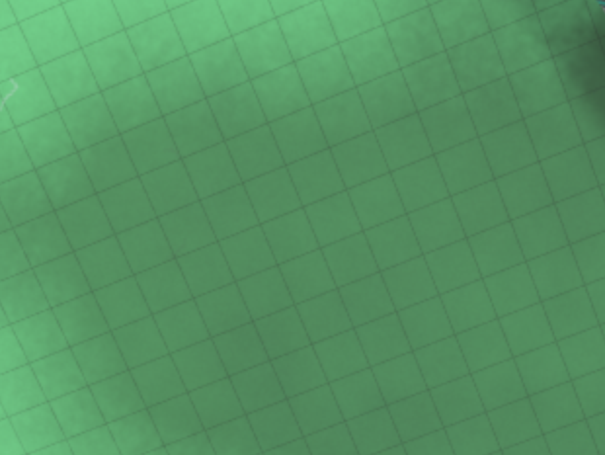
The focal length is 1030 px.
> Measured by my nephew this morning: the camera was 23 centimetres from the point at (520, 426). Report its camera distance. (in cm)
23 cm.
